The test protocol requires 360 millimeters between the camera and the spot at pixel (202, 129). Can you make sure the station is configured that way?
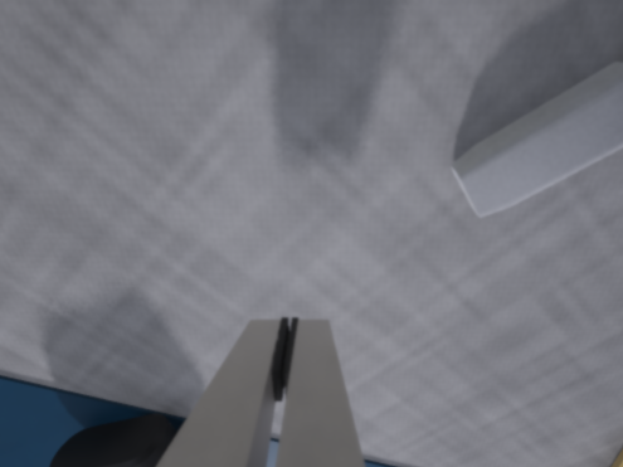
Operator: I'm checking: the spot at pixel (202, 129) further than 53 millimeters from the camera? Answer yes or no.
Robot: yes
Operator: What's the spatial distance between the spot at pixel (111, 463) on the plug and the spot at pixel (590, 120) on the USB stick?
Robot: 147 millimeters
